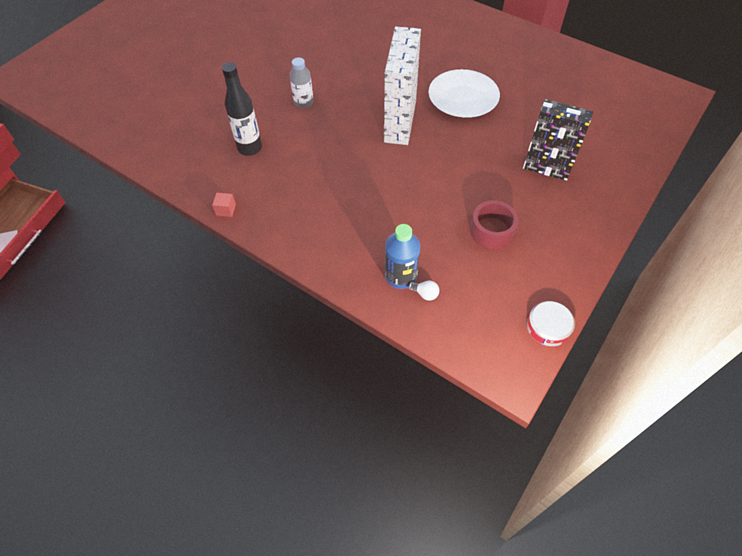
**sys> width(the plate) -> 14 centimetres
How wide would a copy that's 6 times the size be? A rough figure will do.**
It works out to 84 centimetres.

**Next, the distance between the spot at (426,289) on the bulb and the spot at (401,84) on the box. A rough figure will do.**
36 centimetres

